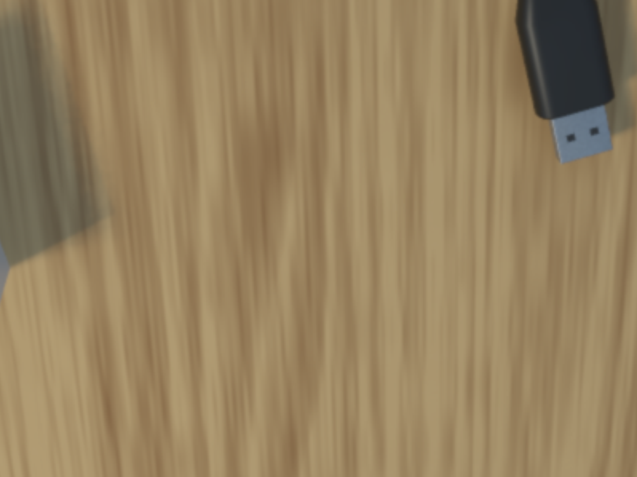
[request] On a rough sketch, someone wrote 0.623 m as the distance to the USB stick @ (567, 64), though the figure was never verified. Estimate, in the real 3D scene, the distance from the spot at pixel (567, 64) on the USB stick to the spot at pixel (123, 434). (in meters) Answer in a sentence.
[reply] They're about 0.142 m apart.
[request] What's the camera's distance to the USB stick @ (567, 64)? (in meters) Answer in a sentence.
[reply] That's 0.299 m.
